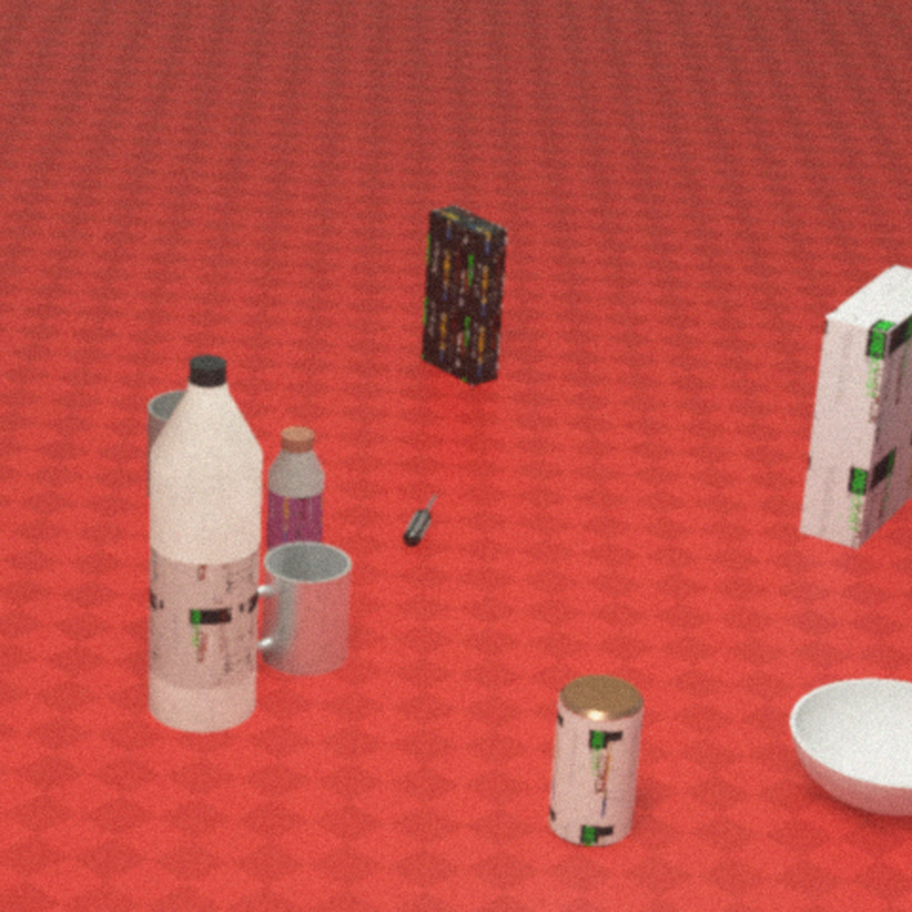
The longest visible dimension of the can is 0.13 m.
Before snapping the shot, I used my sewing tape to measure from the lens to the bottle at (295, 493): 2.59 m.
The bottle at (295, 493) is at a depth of 2.59 m.
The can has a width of 0.07 m.
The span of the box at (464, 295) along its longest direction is 0.19 m.
